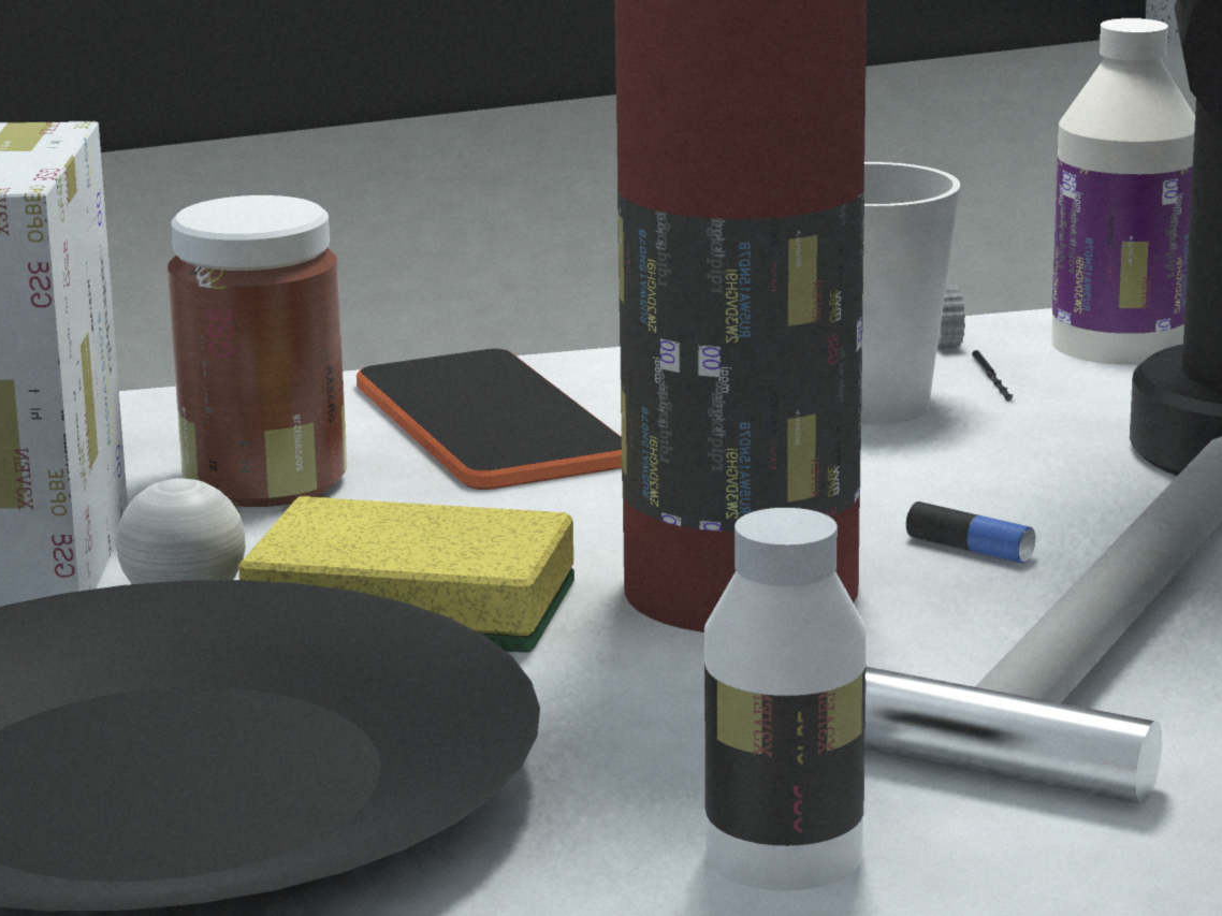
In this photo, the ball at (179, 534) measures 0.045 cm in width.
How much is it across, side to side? It looks closer to 0.045 m, so I'd double-check that 0.045 cm.
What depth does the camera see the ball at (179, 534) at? 1.06 m
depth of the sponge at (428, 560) 1.054 m
